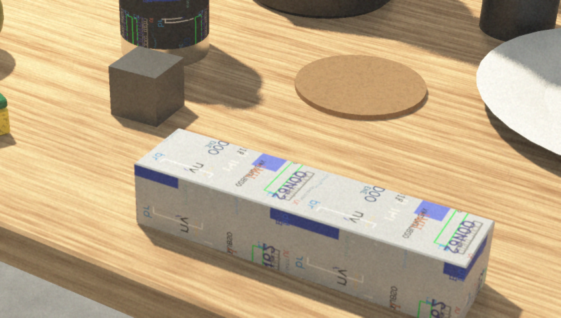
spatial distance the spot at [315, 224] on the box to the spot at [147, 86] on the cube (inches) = 7.7
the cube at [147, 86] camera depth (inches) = 27.5
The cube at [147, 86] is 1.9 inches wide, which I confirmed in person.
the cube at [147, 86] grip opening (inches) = 1.9
